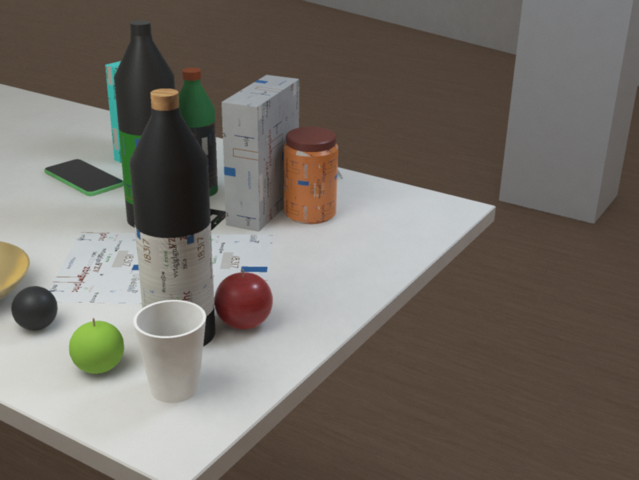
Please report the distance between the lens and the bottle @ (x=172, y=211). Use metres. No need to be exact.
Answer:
About 0.96 meters from the camera.
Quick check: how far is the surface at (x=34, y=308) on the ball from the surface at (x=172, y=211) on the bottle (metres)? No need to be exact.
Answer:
About 0.24 meters, straight-line.
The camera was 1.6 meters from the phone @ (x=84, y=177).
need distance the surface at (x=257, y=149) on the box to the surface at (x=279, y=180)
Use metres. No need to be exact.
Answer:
Straight line: 0.12 meters.
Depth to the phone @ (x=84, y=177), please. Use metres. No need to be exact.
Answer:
You said it's 1.6 meters.
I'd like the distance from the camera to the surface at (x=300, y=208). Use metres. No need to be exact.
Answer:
1.44 meters.
